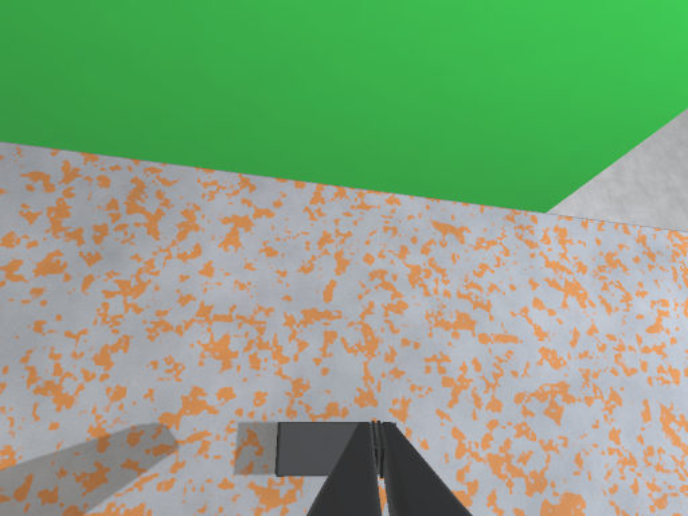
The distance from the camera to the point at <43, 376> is 22.3 centimeters.
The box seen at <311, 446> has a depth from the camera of 21.7 centimeters.
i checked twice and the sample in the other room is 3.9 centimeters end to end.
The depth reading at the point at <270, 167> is 87.4 centimeters.
